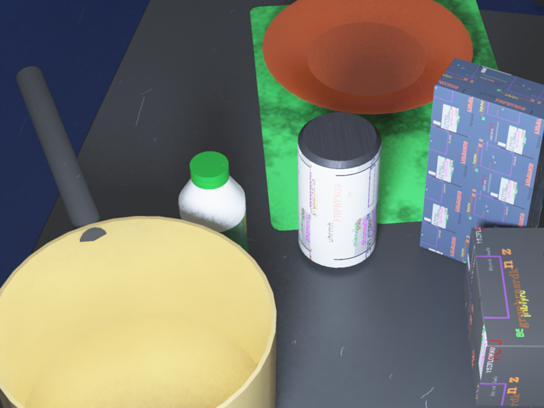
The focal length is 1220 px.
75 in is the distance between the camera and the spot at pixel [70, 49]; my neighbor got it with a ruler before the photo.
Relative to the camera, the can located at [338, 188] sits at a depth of 31.6 in.
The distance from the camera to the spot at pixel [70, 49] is 75 in.
